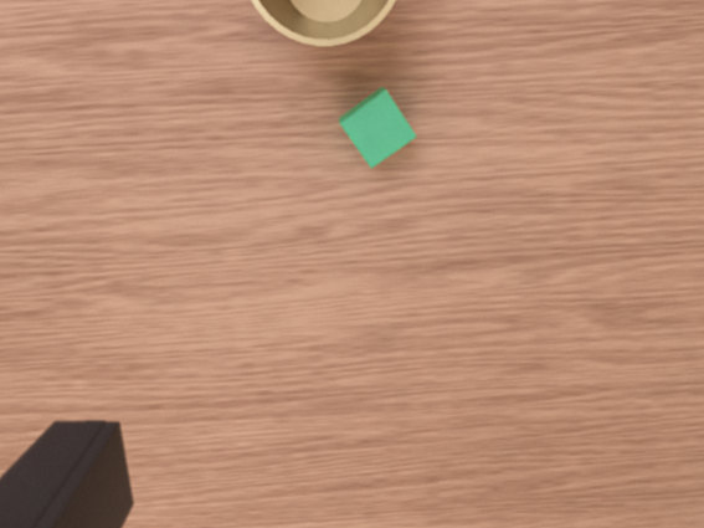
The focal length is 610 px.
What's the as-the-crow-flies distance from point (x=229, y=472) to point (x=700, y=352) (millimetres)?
384 mm.
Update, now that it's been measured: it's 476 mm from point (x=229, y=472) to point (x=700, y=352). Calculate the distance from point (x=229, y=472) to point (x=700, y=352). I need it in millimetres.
476 mm.
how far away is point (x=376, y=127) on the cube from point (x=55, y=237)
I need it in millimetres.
294 mm.
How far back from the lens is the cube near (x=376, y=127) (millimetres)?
460 mm.
